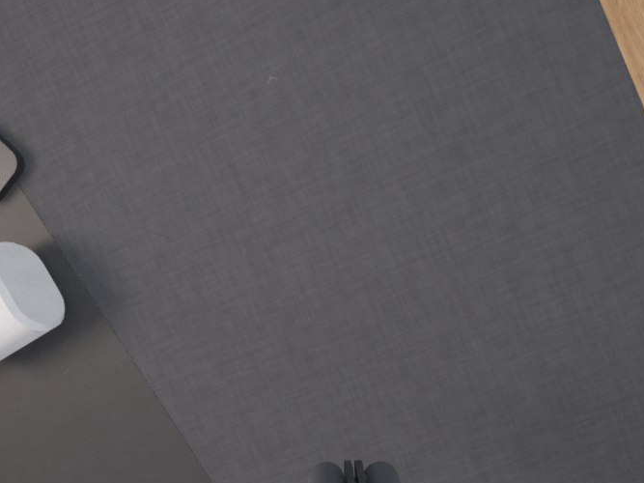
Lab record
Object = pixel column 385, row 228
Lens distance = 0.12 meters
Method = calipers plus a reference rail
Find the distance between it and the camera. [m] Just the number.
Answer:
0.12
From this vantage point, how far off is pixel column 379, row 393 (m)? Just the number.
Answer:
0.12
